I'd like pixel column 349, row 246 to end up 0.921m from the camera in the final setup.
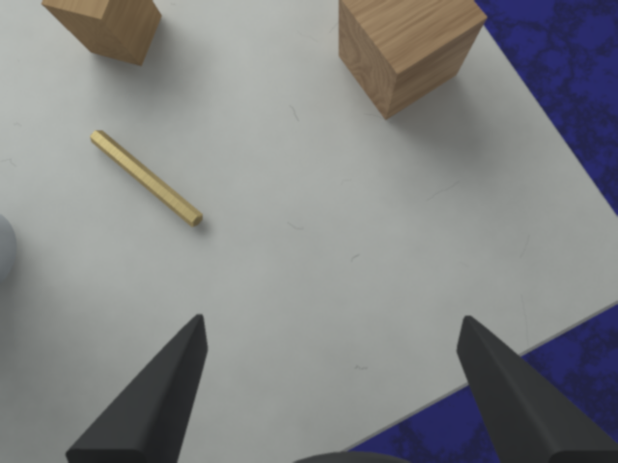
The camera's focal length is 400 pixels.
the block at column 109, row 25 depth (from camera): 0.194m.
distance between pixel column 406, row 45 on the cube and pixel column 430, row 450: 1.101m.
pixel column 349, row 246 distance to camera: 0.202m.
